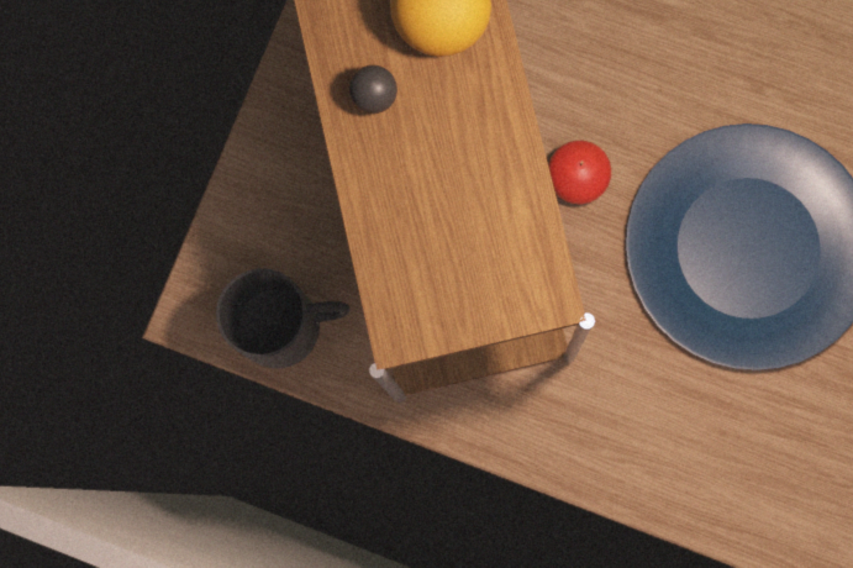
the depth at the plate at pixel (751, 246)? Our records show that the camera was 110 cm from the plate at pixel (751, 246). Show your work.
Depth ≈ 110.0 cm (your figure)
No estimate is needed, so the answer is 110.0 cm.
